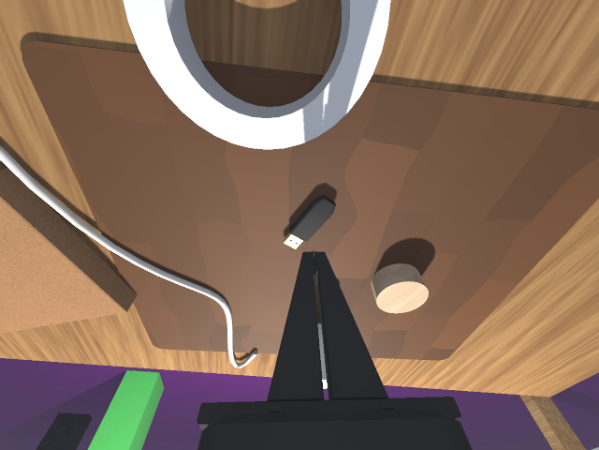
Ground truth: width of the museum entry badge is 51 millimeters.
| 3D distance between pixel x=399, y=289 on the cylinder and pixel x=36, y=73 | 276 millimeters. |
